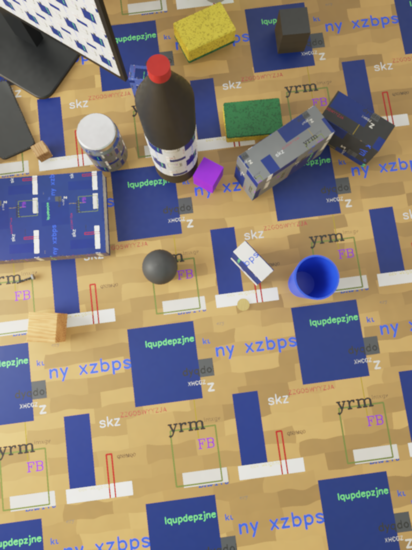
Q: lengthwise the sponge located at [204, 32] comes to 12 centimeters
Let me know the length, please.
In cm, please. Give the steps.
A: True size = 12.0 cm, as given
So the length is 12.0 cm.
